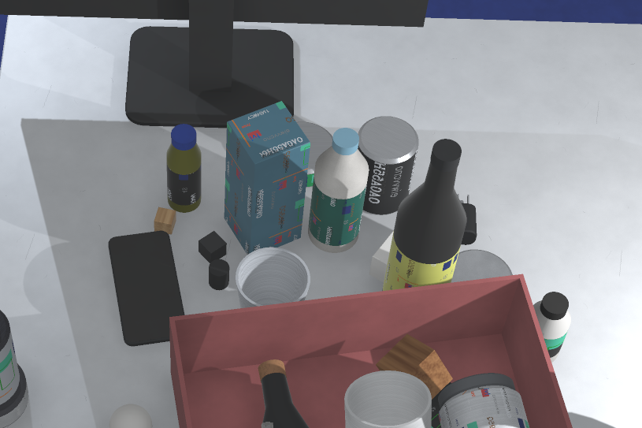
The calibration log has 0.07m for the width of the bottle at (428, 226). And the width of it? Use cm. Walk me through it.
True span ≈ 7.0 cm, as given
So the width is 7.0 cm.
